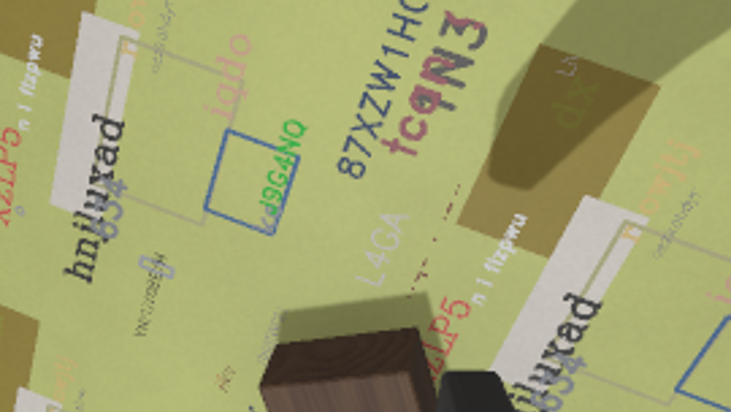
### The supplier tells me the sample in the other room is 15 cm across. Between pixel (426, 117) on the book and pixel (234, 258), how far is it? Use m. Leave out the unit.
0.034

